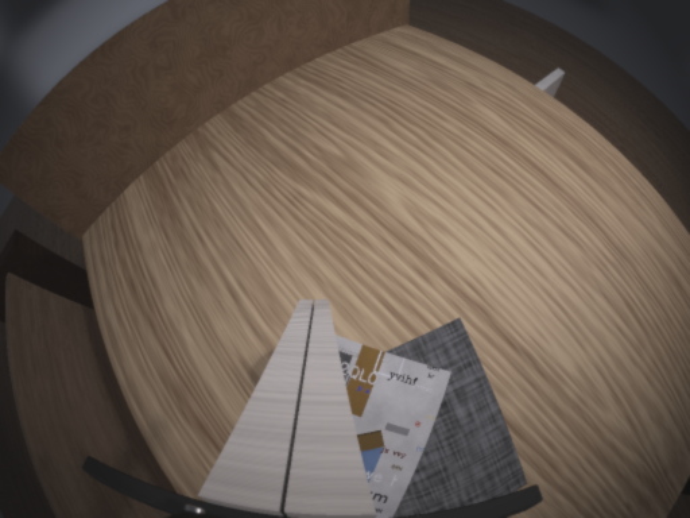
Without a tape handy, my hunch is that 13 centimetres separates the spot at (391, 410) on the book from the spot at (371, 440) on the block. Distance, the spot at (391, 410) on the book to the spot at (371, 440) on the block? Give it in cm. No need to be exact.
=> 4
